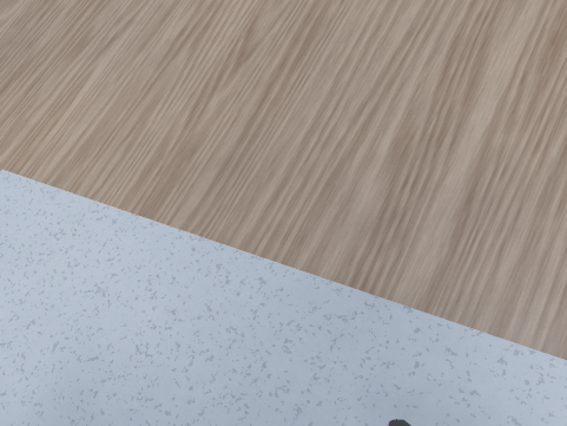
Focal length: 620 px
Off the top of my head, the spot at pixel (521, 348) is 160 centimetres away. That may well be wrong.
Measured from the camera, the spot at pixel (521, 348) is 17 centimetres away.
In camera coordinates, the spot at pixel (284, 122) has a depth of 22.9 centimetres.
